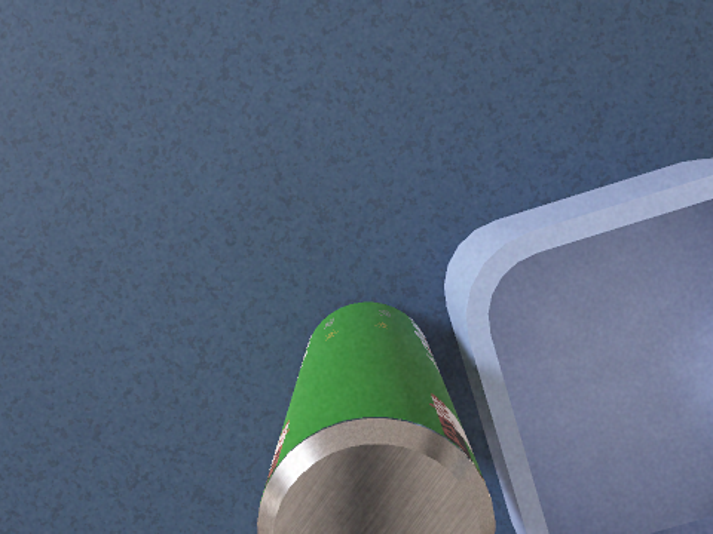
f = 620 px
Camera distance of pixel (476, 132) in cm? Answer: 25.2
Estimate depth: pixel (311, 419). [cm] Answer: 14.5
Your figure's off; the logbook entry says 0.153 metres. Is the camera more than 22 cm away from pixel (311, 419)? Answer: No
